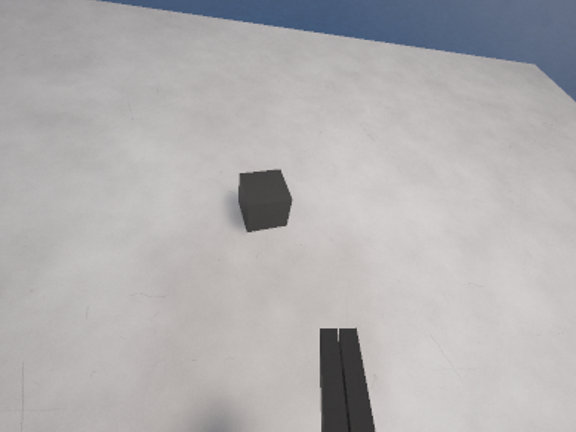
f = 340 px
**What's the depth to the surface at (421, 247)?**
11.5 in

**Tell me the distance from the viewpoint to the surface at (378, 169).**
13.8 in

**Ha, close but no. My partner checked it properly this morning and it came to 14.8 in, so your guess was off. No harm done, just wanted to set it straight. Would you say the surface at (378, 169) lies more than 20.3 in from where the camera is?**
nope

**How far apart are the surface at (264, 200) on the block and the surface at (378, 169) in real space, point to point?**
6.4 in

